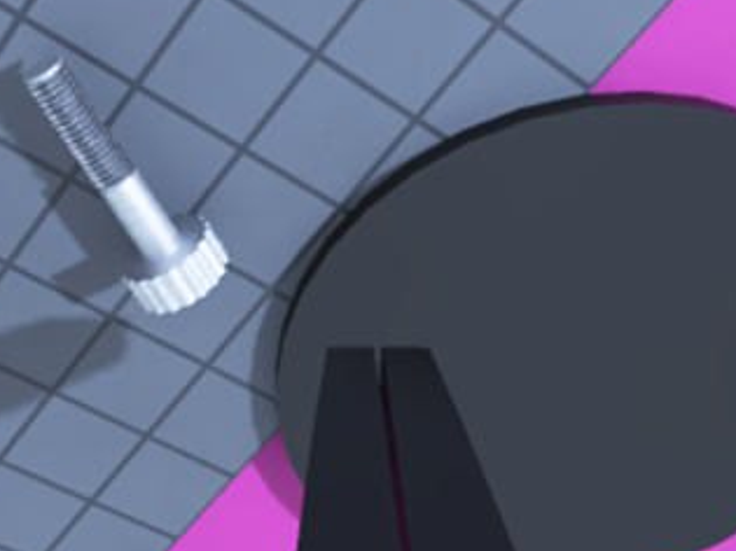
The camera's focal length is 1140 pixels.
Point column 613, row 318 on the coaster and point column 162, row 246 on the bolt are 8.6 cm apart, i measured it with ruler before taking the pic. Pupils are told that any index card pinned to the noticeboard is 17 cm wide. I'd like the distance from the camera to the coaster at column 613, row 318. Approx. 21.7 cm.
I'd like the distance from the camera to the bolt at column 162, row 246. Approx. 18.7 cm.
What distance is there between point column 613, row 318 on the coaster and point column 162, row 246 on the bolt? 8.6 cm.
